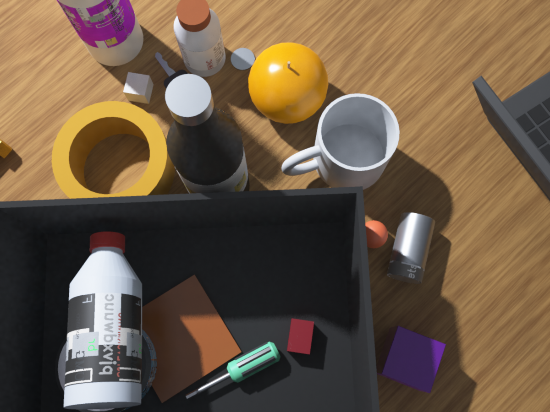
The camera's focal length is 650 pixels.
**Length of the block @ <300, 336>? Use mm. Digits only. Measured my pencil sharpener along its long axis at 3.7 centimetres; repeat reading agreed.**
30

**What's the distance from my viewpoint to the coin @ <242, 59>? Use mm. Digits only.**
675

